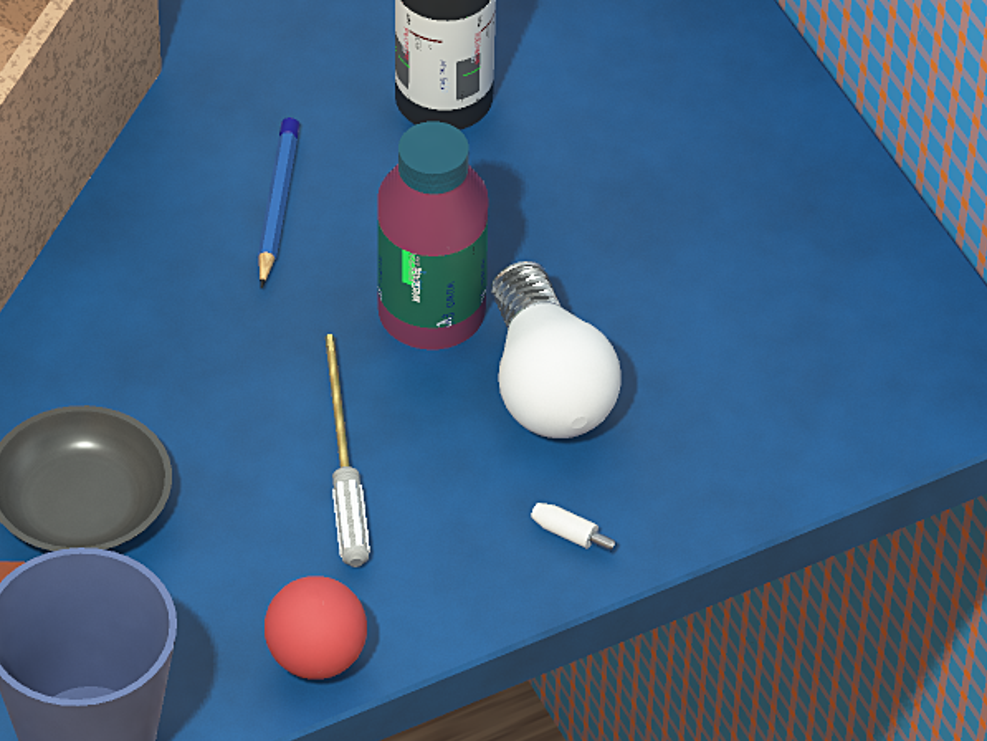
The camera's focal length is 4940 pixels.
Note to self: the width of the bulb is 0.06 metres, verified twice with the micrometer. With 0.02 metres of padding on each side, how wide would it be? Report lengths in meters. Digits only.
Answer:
0.1
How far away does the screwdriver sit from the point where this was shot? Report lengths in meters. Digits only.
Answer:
2.75
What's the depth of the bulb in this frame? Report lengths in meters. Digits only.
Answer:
2.74
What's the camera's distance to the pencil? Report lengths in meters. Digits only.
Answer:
2.89
